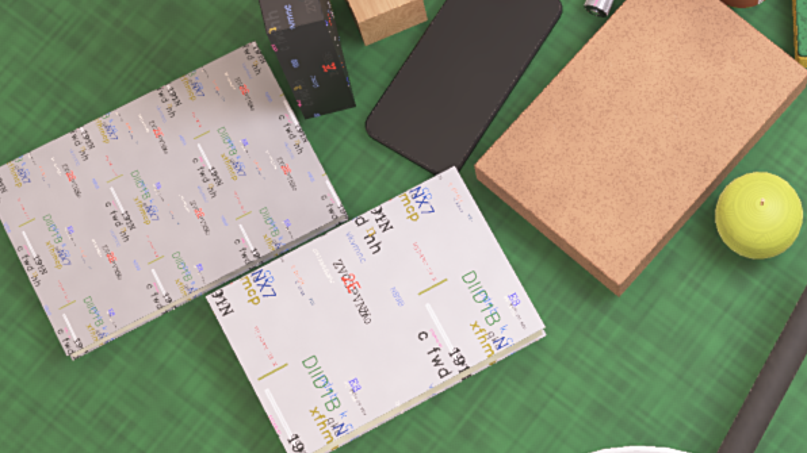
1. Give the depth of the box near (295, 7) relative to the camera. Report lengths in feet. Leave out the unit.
4.3
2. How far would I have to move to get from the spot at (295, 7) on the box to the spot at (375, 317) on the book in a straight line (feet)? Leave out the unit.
0.7
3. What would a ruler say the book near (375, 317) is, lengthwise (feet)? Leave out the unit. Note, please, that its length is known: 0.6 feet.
0.6
